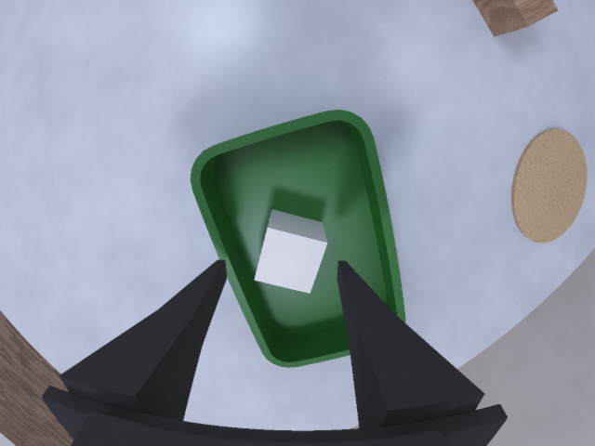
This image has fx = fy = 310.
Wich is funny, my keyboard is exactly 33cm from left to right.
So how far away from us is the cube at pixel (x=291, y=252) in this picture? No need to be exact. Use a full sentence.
The range from the camera to the cube at pixel (x=291, y=252) is 17cm.
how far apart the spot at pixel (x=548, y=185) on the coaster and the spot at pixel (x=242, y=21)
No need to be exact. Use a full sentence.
A straight line from the spot at pixel (x=548, y=185) on the coaster to the spot at pixel (x=242, y=21) would be 26cm long.
